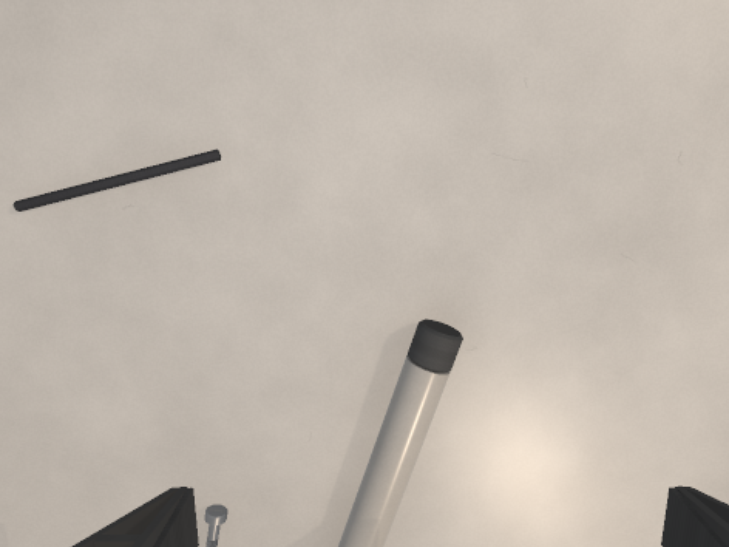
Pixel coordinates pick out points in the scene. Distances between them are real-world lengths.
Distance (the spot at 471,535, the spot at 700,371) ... 100 mm
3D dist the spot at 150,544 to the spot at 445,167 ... 126 mm
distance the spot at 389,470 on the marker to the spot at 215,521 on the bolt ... 65 mm
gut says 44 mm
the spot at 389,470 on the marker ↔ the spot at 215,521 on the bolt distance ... 65 mm
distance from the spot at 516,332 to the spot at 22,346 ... 164 mm
